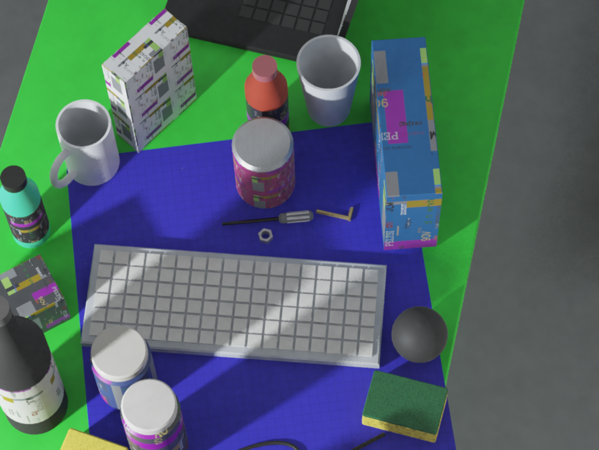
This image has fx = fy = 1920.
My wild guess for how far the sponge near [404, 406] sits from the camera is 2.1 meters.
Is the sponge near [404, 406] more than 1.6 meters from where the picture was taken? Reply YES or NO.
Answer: YES
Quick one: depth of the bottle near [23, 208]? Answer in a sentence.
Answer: Seen from the camera, the bottle near [23, 208] lies at a depth of 2.26 meters.
